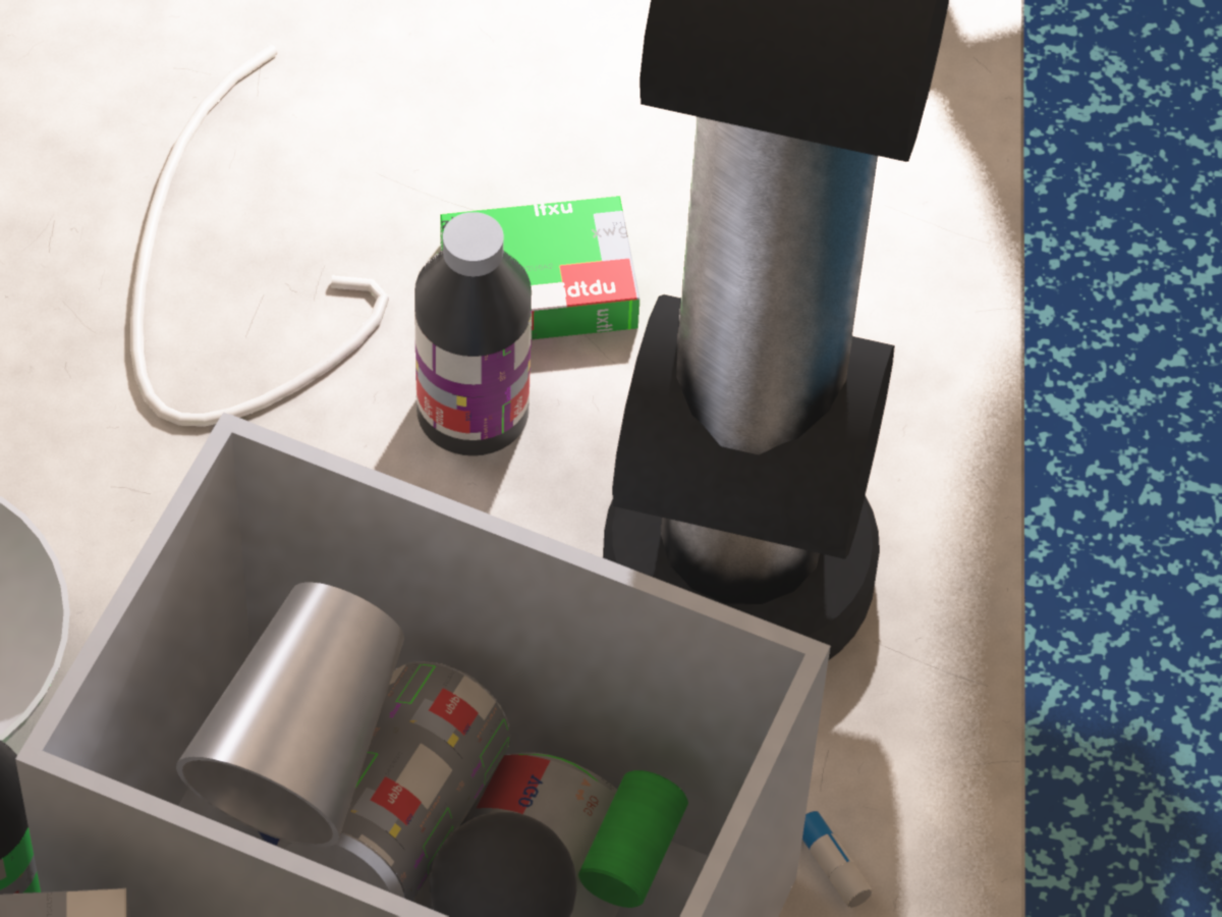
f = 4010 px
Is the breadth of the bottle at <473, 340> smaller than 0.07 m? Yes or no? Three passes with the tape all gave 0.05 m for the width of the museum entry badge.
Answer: Yes
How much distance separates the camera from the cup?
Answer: Roughly 1.76 m
